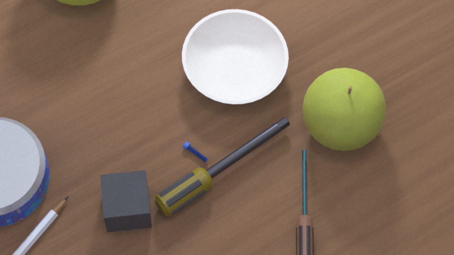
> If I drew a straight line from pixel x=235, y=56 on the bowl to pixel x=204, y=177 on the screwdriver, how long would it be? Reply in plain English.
Straight-line distance, pixel x=235, y=56 on the bowl to pixel x=204, y=177 on the screwdriver: 122 mm.
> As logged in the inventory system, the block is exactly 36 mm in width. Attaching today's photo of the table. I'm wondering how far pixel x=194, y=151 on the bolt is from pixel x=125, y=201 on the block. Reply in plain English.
From pixel x=125, y=201 on the block to pixel x=194, y=151 on the bolt it is 82 mm.
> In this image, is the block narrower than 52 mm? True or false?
True
